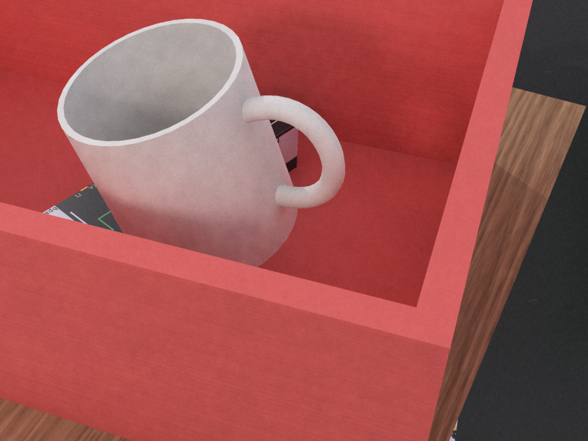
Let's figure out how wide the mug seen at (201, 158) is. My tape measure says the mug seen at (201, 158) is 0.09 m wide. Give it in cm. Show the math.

True size ≈ 9.0 cm (from the question)
There's nothing to calculate: the width is 9.0 cm.
